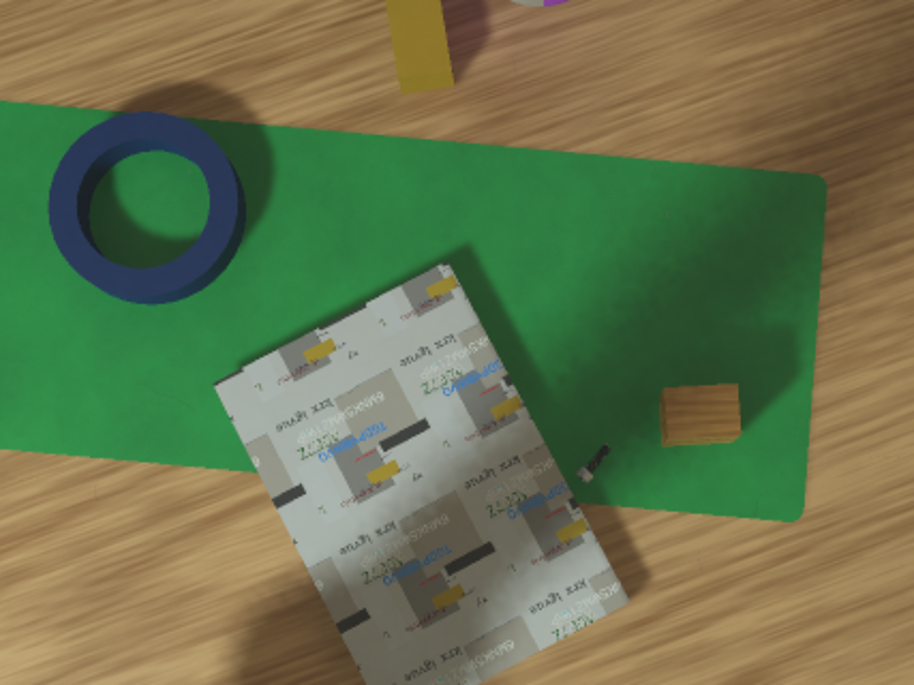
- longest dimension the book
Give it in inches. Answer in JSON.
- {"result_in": 8.6}
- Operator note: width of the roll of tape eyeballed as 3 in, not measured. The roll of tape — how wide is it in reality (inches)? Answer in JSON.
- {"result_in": 4.5}
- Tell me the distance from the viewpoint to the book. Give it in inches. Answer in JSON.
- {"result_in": 33.7}
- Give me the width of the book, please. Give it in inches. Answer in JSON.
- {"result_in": 5.9}
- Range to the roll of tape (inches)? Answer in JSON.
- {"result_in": 34.6}
